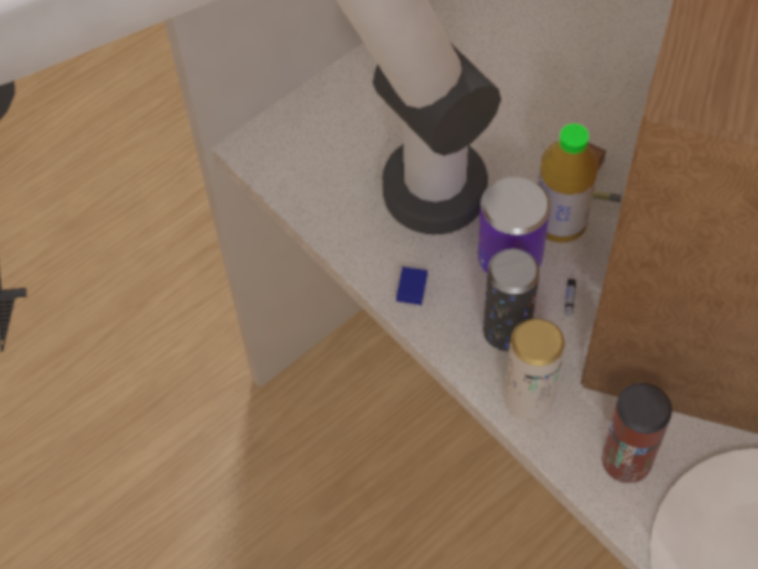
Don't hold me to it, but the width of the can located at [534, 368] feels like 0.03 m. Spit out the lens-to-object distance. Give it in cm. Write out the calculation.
True size ~ 5.2 cm
Edge pixels: (507, 365), (560, 372)
Size in the image = sqrt((560 - 507)**2 + (372 - 365)**2) = 53 px
Focal length ~ 1330 px
Depth = focal length * true size / size in the image = 1330 * 5.2 / 53 = 130.5 cm
